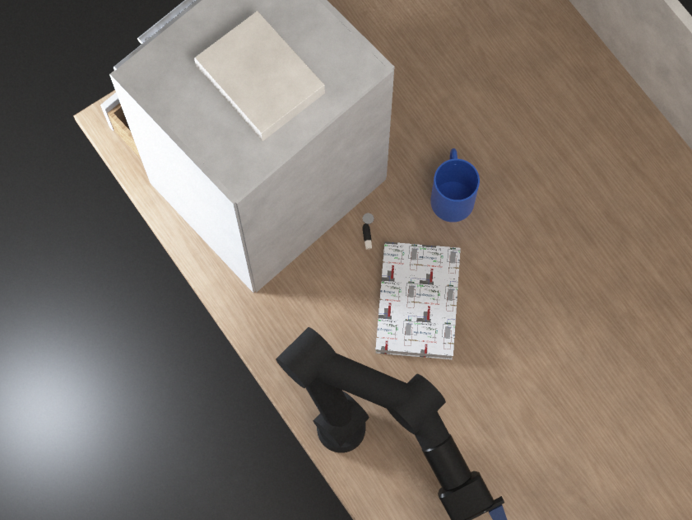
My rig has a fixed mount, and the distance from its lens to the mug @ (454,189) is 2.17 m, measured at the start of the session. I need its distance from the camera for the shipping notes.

I'll go with the given 2.17 m.

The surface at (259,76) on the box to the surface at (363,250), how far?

Straight line: 0.44 m.

